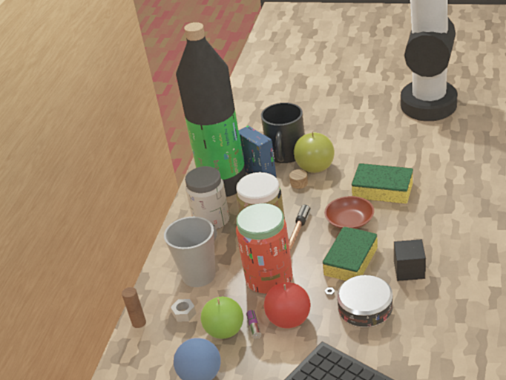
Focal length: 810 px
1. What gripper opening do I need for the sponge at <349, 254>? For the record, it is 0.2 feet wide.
0.2 feet
